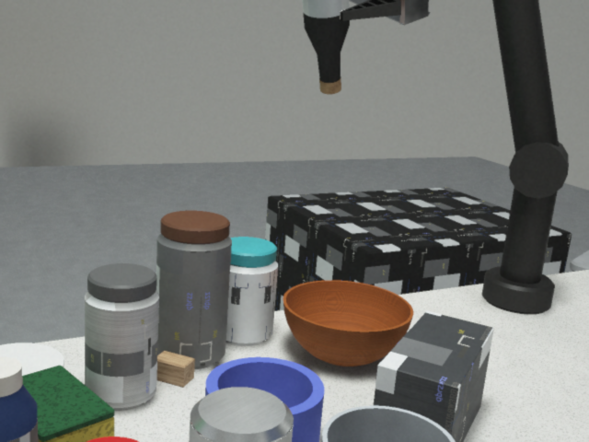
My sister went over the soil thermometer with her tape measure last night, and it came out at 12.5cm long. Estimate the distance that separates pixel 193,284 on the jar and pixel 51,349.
16.2cm
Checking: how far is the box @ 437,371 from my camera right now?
54cm
